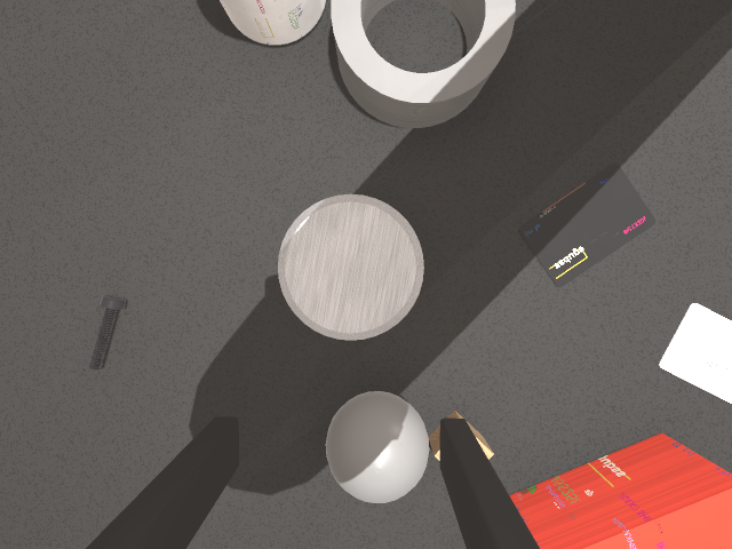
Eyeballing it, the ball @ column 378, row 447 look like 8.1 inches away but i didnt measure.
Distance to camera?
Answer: approximately 9.5 inches
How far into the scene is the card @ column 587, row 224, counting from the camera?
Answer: approximately 11.8 inches
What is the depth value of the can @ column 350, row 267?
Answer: approximately 7.1 inches
